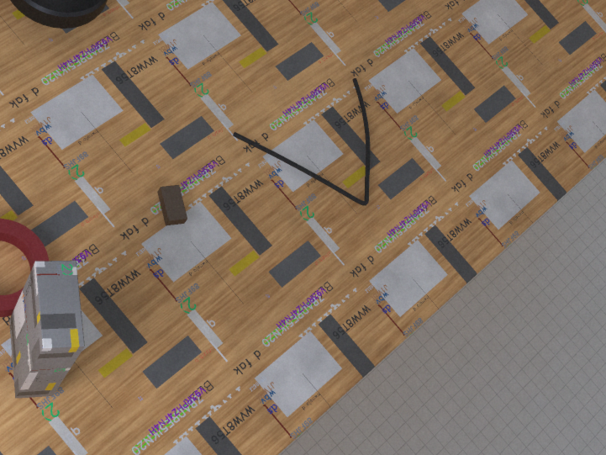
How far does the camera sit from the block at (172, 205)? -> ~1.462 m
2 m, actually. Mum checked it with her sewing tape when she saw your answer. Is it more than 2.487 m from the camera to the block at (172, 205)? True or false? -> false
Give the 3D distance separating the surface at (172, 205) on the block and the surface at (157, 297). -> ~0.159 m
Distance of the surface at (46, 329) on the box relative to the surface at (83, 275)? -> ~0.327 m
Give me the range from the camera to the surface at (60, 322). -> ~1.609 m
